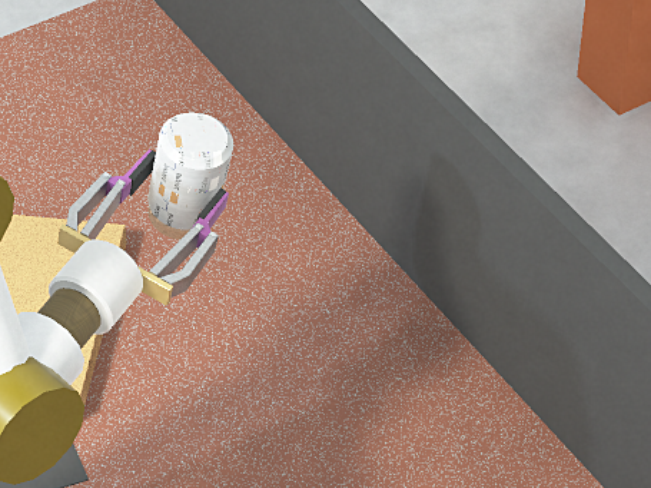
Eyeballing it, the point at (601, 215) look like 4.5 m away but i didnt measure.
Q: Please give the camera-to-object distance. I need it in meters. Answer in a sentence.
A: In camera coordinates, the point at (601, 215) has a depth of 3.8 m.
